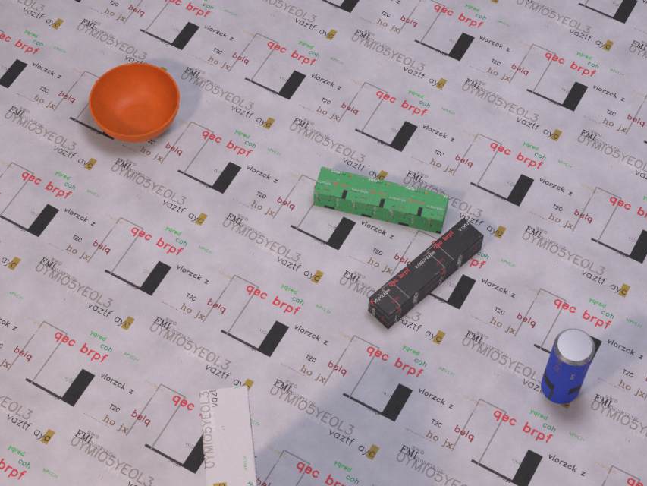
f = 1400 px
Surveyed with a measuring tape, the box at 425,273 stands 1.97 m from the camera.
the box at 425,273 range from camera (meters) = 1.97
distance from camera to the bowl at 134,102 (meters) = 2.16
